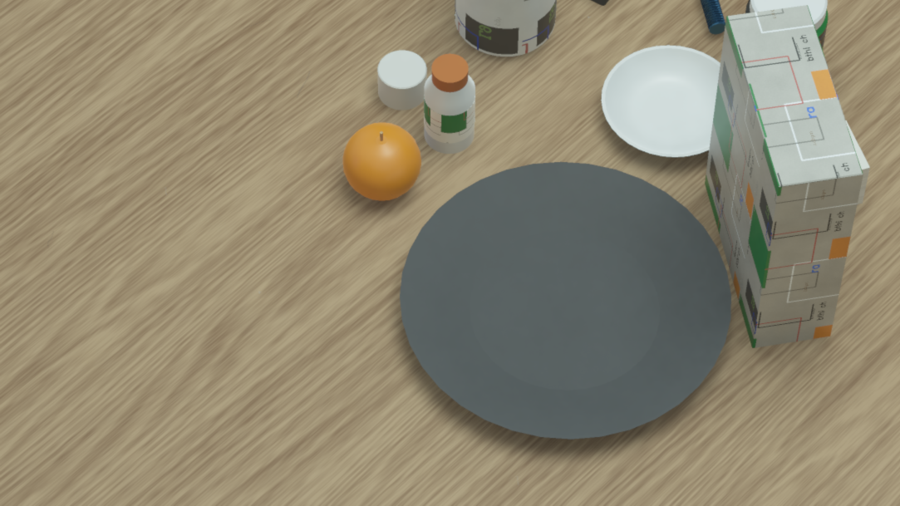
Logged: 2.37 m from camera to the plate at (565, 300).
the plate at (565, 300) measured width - 0.26 m
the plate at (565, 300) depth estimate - 2.37 m
